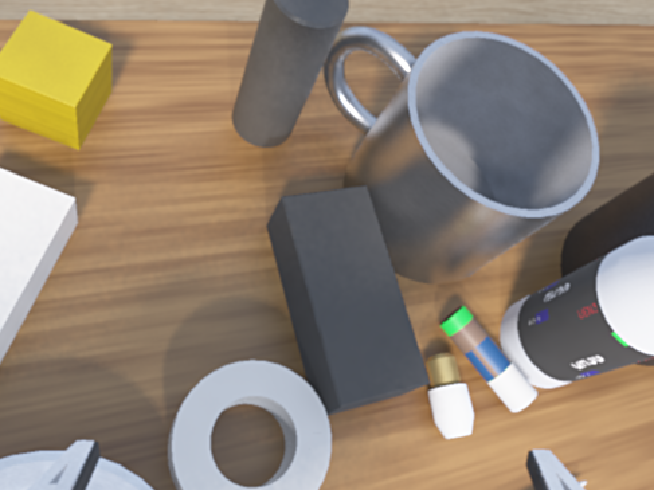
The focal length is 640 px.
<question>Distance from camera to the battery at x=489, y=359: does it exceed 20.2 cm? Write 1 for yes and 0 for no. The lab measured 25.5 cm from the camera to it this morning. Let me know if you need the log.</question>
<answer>1</answer>
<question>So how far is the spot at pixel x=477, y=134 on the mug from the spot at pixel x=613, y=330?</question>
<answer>about 11.2 cm</answer>
